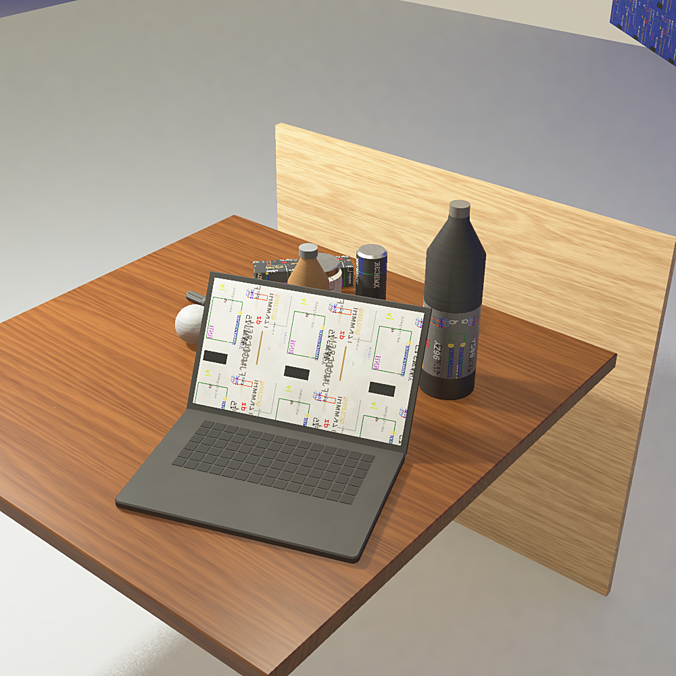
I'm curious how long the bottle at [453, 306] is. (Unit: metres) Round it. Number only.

0.3

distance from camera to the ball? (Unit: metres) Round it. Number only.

1.7

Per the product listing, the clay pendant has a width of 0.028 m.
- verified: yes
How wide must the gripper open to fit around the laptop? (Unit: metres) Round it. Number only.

0.3

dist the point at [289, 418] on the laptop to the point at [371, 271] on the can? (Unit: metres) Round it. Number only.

0.3

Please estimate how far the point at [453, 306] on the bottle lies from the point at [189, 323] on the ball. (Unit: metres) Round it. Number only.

0.5

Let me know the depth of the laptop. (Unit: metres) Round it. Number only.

1.5

